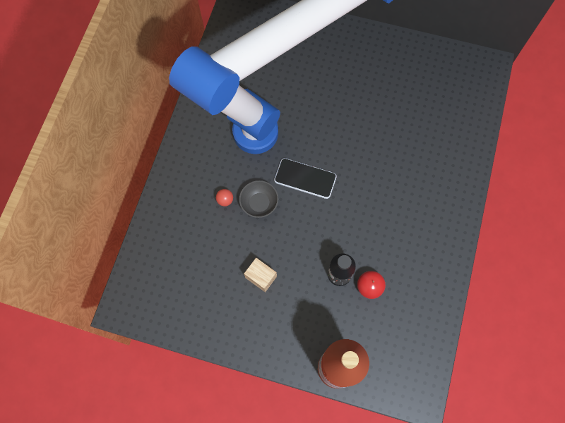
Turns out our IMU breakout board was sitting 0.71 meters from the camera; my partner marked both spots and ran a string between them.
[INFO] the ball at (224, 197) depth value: 1.423 meters
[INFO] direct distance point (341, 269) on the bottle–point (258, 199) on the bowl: 0.301 meters
